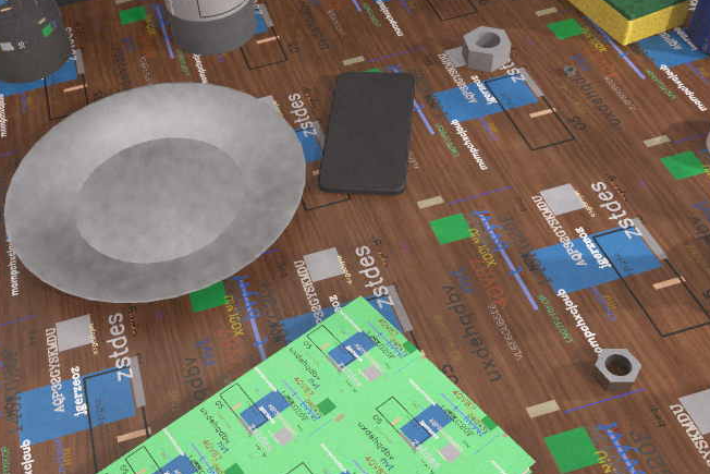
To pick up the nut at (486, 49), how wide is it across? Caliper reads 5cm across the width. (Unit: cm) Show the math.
True span ≈ 5.0 cm (as stated)
So the width is 5.0 cm.
